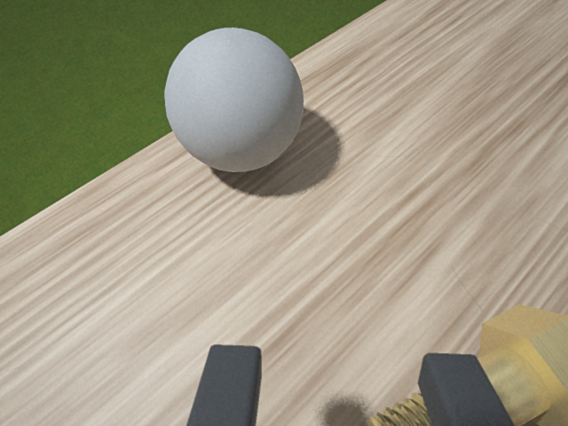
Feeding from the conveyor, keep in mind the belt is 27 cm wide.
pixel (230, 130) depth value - 13.2 cm
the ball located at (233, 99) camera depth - 12.7 cm
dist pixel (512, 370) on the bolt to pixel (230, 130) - 11.5 cm
